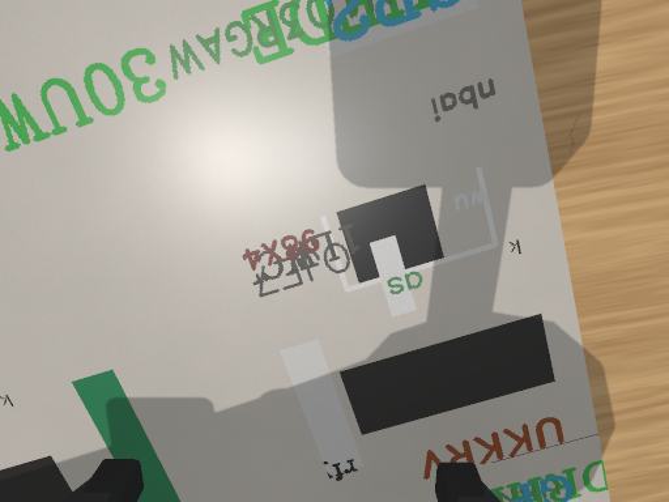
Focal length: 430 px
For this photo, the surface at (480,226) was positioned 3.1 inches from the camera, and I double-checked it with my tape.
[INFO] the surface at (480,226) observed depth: 3.1 inches.
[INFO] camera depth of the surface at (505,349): 3.4 inches.
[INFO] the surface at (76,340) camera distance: 3.3 inches.
